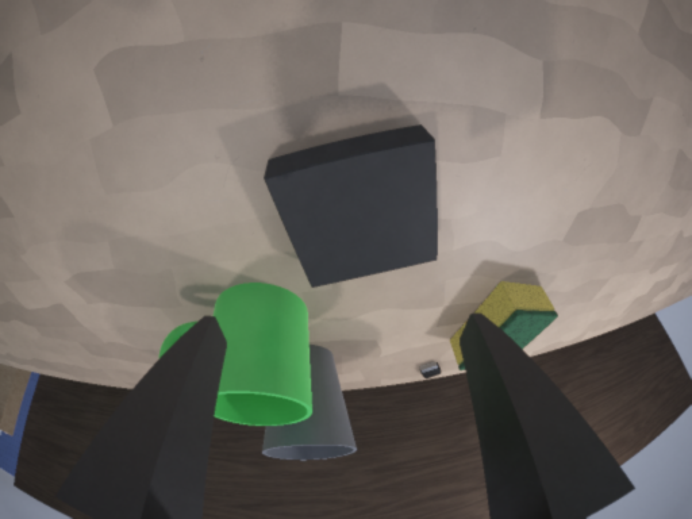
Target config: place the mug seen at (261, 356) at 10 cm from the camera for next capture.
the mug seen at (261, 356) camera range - 17.3 cm
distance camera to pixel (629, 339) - 61.8 cm
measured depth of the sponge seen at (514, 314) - 22 cm
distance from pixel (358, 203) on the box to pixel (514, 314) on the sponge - 16.6 cm
